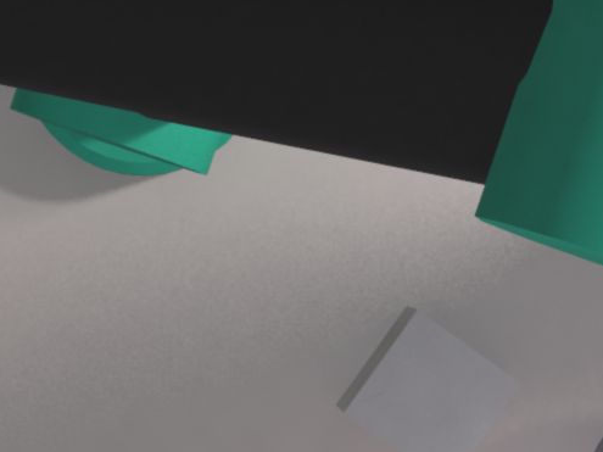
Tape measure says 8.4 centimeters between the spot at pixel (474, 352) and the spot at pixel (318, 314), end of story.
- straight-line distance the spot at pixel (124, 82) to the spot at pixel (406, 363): 60 centimeters.
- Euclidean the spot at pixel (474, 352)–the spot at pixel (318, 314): 8.4 centimeters.
